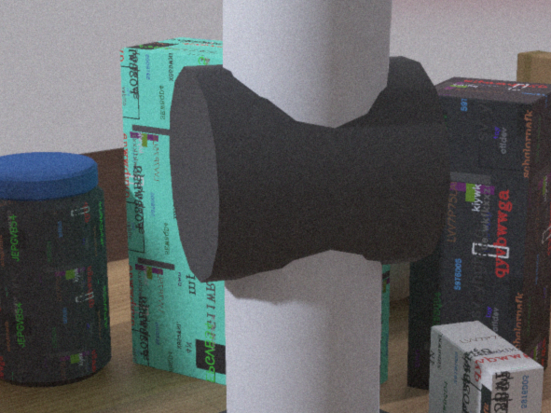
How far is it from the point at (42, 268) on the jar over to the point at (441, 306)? 24.7 centimeters
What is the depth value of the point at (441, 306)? 81.2 centimeters
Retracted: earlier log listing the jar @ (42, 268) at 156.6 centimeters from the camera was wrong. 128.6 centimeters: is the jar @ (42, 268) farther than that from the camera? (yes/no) no
